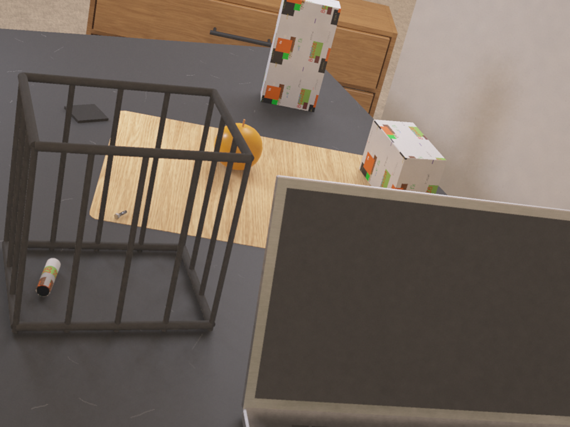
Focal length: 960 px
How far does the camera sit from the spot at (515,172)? 154.7 cm.
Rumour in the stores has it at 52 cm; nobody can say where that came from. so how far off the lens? 154.7 cm.
